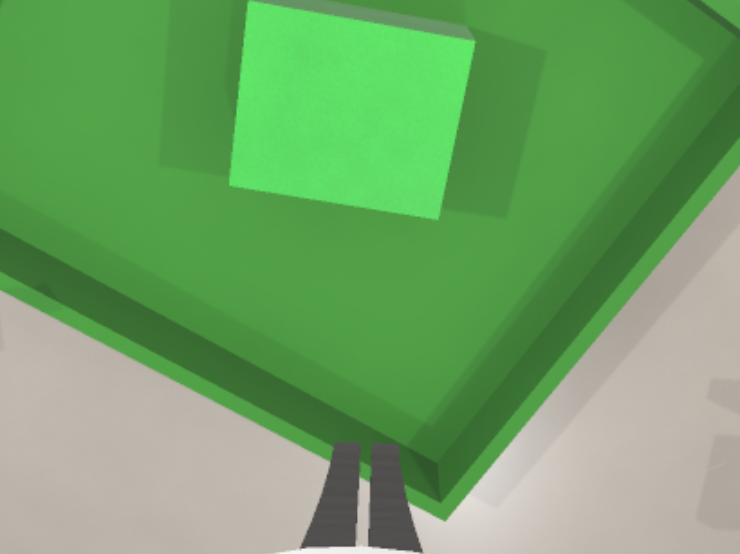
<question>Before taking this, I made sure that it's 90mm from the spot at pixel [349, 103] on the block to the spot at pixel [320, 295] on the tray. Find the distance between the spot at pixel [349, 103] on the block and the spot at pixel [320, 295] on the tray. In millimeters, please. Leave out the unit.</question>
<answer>90</answer>
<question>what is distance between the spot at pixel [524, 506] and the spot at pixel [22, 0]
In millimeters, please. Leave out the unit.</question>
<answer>282</answer>
